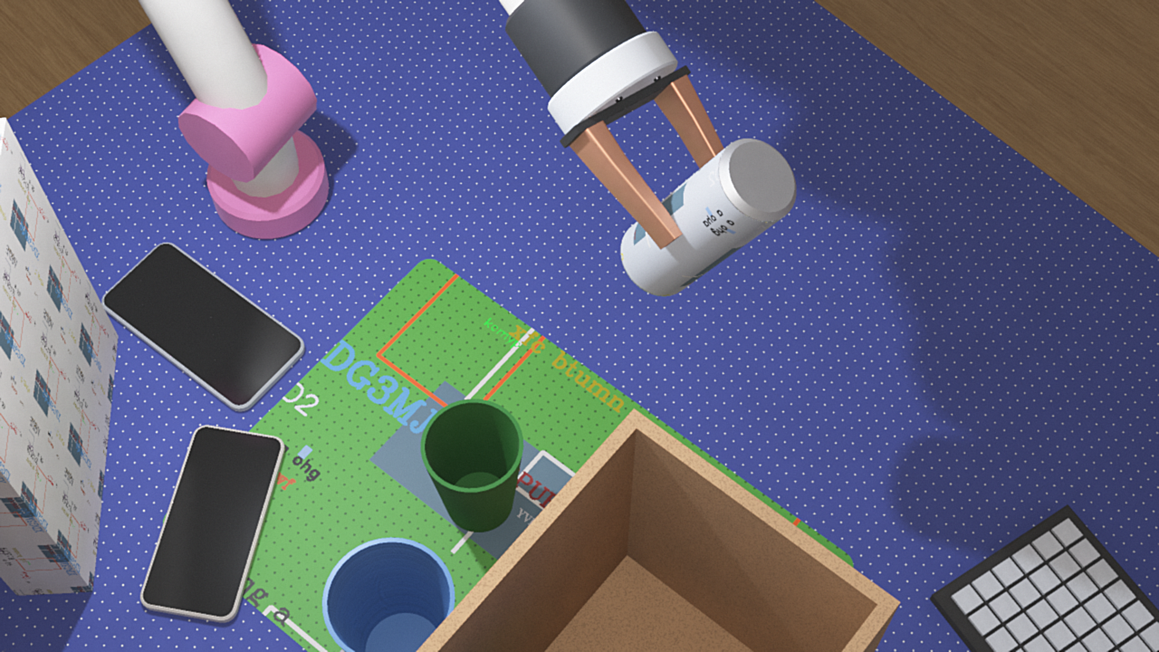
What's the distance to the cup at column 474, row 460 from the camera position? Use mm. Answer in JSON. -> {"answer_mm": 1205}
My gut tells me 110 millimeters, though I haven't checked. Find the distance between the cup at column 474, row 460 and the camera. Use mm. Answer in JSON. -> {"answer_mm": 1205}
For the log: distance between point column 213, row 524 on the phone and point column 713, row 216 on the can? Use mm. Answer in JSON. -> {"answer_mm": 480}
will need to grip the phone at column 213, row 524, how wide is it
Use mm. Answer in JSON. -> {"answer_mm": 73}
